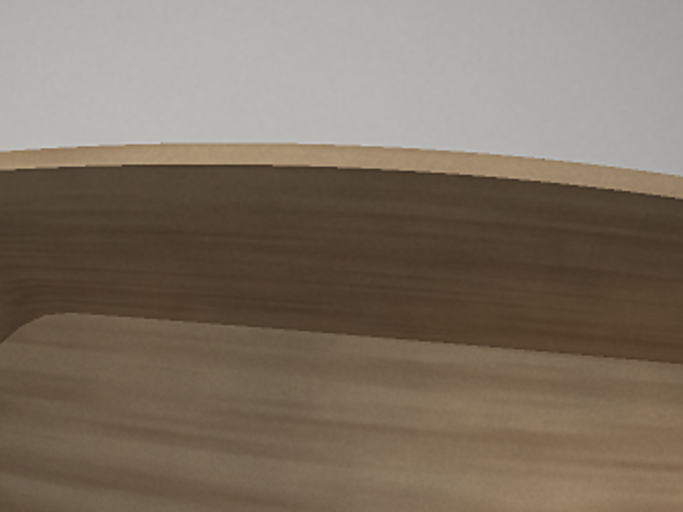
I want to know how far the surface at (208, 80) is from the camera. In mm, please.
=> 209
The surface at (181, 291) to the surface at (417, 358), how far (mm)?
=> 58
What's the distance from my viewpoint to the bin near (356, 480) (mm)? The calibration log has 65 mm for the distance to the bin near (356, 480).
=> 65
